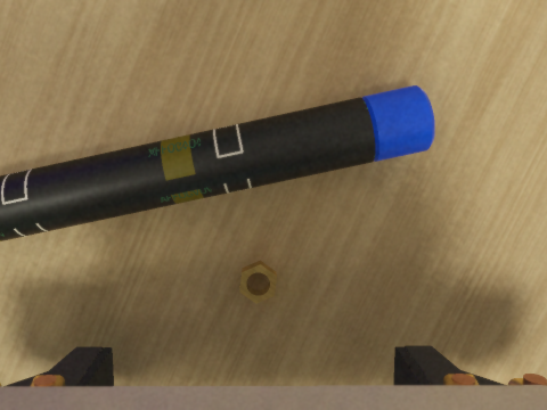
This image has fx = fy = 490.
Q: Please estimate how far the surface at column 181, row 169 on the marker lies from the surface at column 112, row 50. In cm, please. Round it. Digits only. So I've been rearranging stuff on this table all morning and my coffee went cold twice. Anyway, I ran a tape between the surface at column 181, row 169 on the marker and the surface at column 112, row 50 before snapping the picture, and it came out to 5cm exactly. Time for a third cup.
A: 5
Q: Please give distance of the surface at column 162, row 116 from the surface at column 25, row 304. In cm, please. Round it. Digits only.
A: 8
